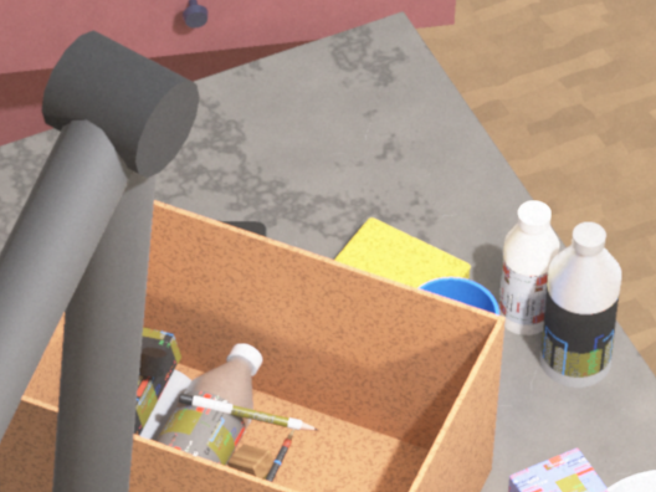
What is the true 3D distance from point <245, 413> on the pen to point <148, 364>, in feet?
0.3
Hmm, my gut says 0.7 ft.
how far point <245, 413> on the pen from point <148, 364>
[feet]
0.3
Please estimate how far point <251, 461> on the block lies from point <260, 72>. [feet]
1.8
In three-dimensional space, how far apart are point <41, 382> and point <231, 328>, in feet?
0.7
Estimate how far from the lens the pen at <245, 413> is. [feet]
12.2
